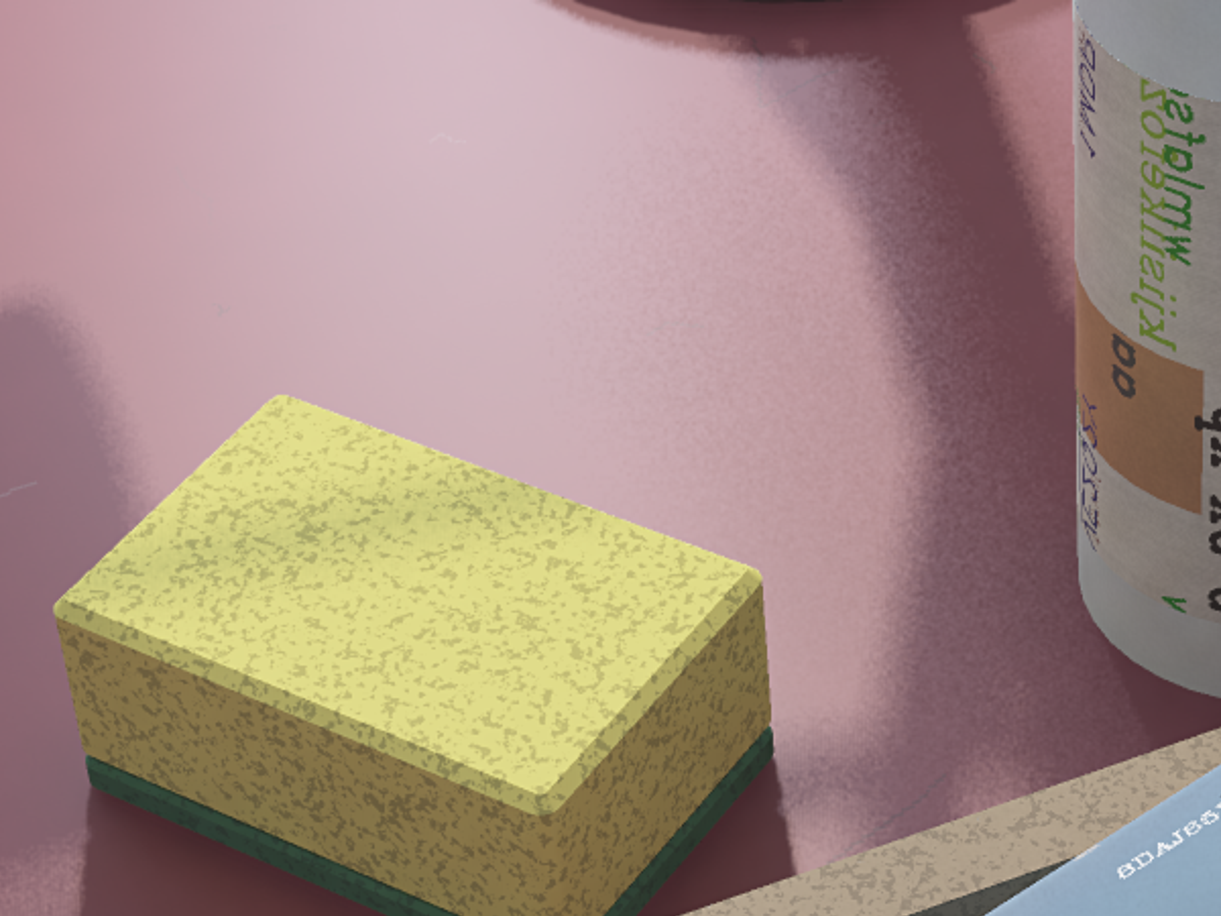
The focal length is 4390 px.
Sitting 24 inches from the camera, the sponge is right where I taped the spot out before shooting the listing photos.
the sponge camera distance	24 inches
